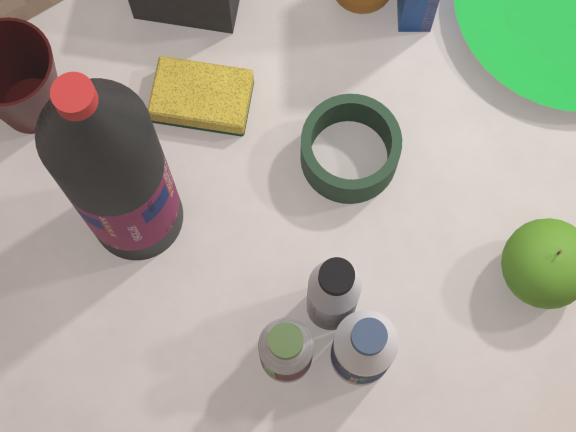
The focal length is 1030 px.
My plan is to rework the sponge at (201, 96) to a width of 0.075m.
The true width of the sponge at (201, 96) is 0.066m.
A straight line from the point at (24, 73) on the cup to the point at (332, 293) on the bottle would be 0.405m long.
